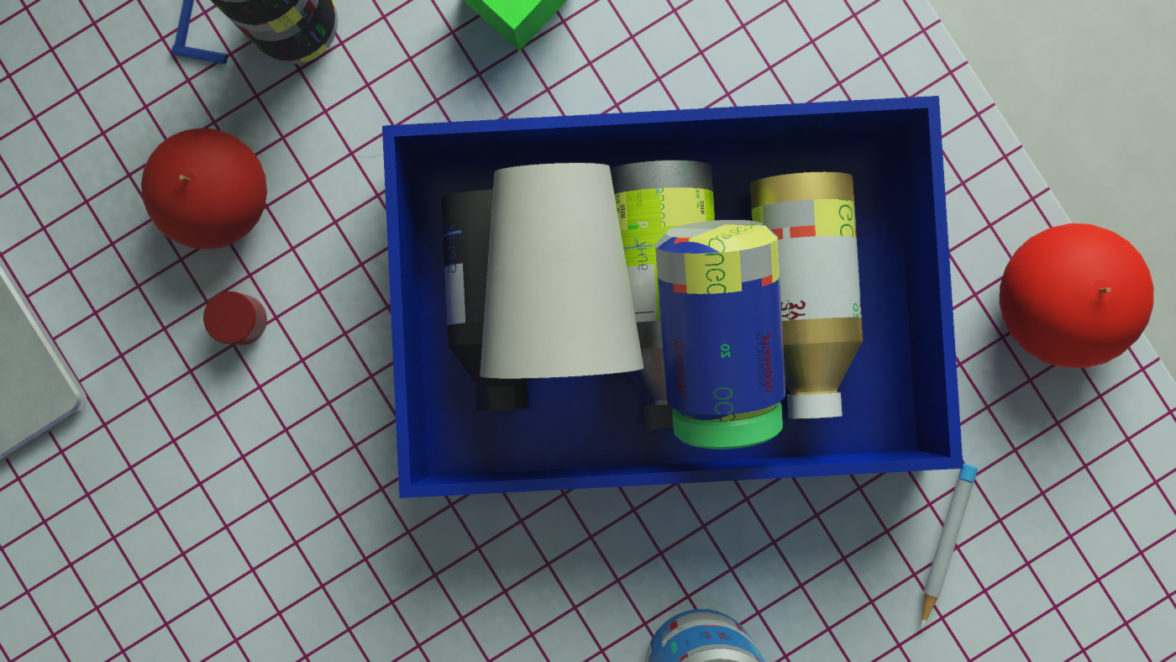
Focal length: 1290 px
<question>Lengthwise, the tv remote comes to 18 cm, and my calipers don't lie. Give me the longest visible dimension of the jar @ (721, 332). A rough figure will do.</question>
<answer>about 12 cm</answer>
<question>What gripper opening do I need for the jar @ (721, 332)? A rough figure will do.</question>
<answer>about 6 cm</answer>
